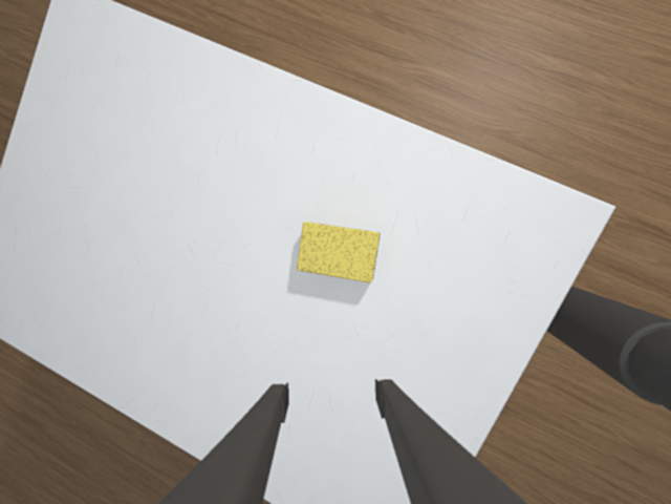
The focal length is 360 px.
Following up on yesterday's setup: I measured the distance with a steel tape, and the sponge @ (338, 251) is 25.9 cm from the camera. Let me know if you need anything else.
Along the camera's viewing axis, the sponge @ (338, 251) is 25.9 cm out.
